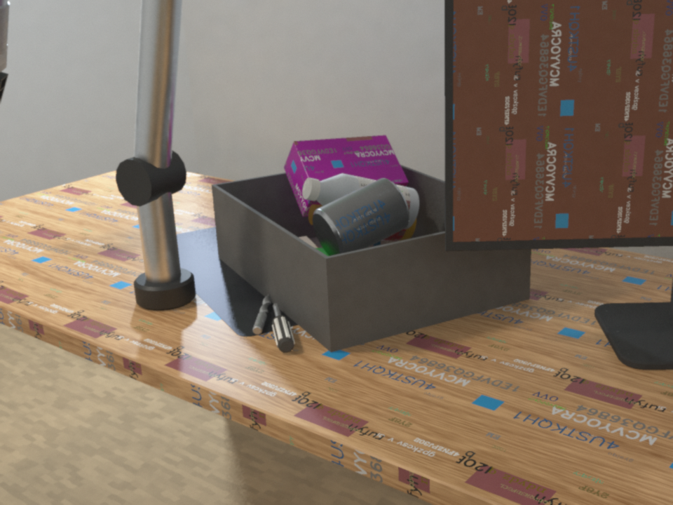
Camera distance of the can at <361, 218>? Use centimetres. 109.1 centimetres
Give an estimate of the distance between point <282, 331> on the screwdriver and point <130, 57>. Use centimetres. 378.3 centimetres
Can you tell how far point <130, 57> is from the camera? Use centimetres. 450.9 centimetres
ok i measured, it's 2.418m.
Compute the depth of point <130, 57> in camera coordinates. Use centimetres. 241.8 centimetres
